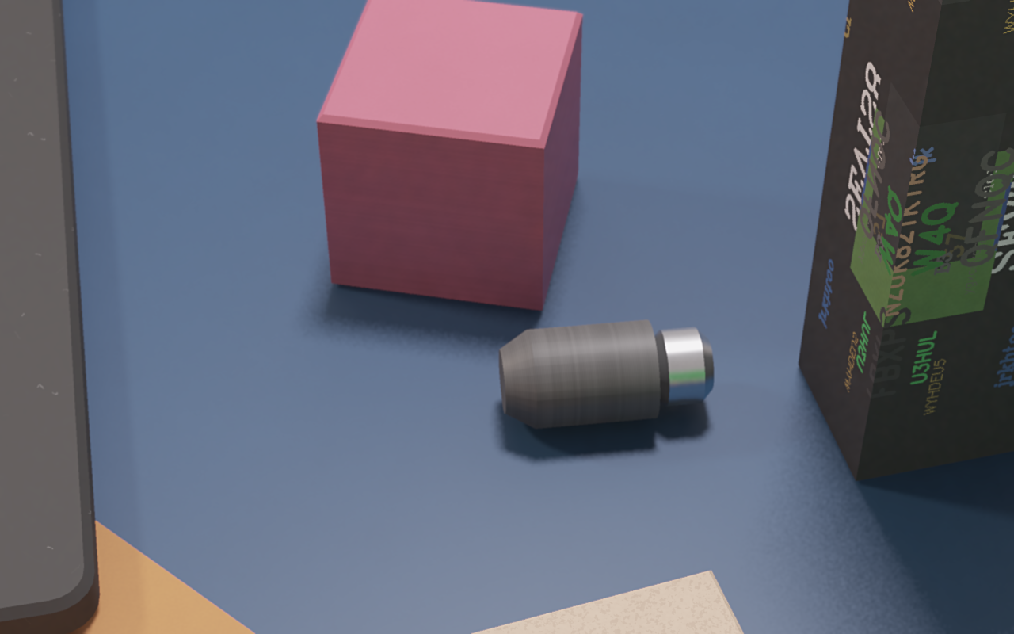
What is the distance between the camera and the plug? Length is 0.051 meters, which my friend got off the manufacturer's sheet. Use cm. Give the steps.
True size = 5.1 cm (your figure)
Edge pixels: (499, 381), (713, 364)
Apparent size = √((713 − 499)² + (381 − 364)²) = 215 px
Focal length ≈ 1940 px
Distance = focal length × true size ÷ apparent size = 1940 × 5.1 ÷ 215 = 46.0 cm
